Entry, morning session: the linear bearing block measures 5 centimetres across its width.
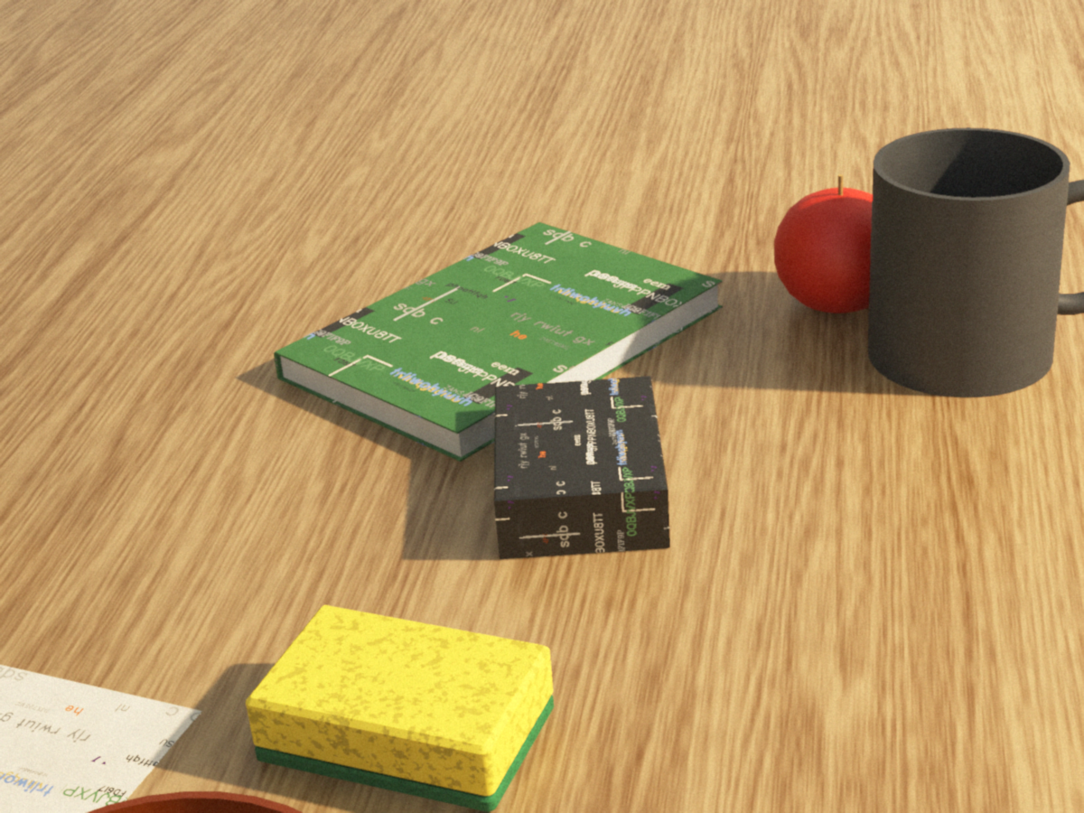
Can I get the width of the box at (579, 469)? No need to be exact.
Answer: 7 centimetres.
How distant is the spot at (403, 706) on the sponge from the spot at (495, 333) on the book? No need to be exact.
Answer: 29 centimetres.
